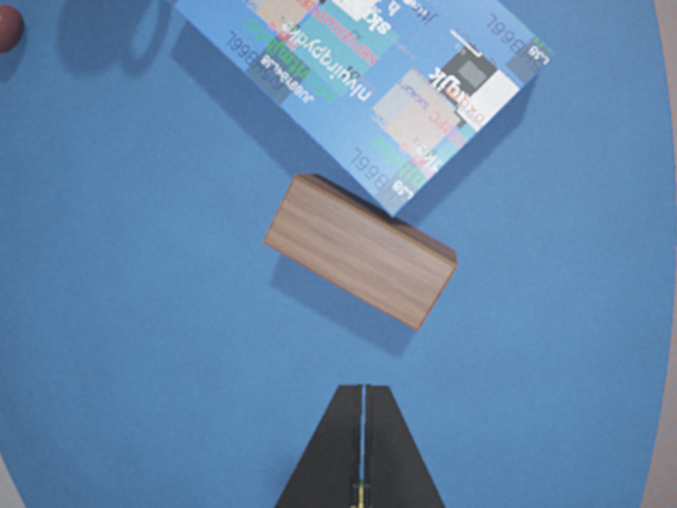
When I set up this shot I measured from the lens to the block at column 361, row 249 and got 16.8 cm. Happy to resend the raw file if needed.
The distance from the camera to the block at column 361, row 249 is 16.8 cm.
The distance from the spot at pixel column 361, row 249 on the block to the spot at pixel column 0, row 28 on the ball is 26.5 cm.
